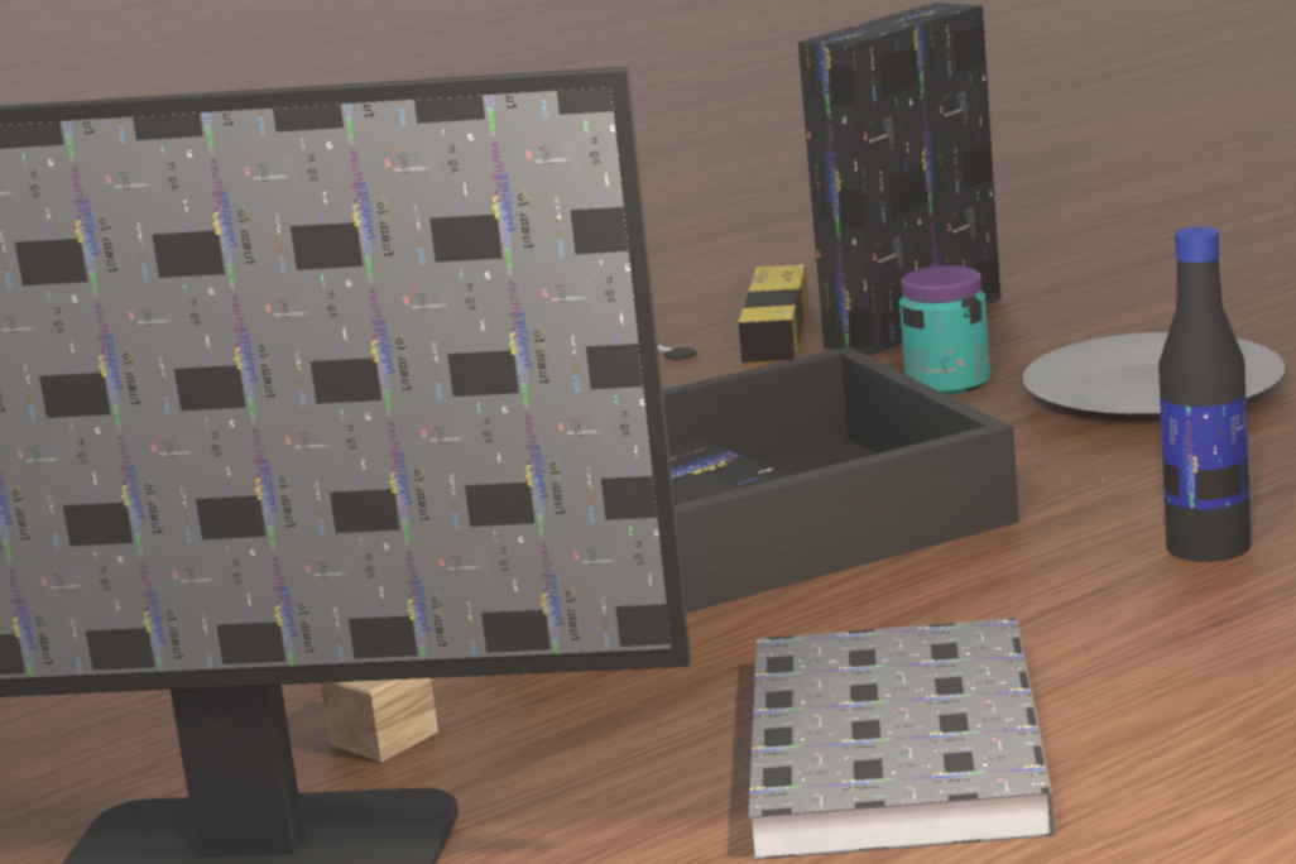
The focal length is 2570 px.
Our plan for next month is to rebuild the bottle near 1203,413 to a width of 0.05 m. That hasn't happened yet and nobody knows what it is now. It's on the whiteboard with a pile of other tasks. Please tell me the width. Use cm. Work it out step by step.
Distance from the camera ≈ 177.7 cm
Edge pixels: (1159, 396), (1246, 392)
Size in pixels = √((1246 - 1159)² + (396 - 392)²) = 87 px
Physical size = distance from the camera × size in pixels / focal length = 177.7 × 87 / 2570 = 6.0 cm
